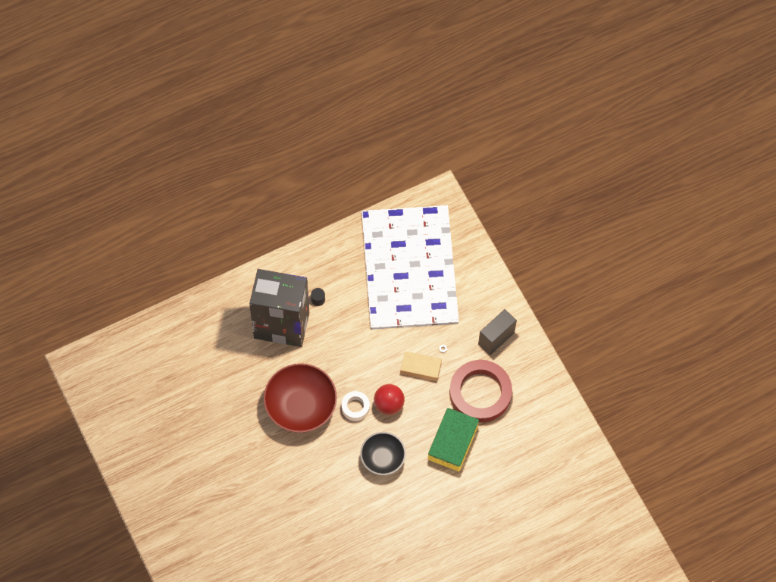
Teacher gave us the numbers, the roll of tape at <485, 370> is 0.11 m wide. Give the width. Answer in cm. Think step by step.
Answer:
True span = 11.0 cm (from the question)
No estimate is needed, so the answer is 11.0 cm.
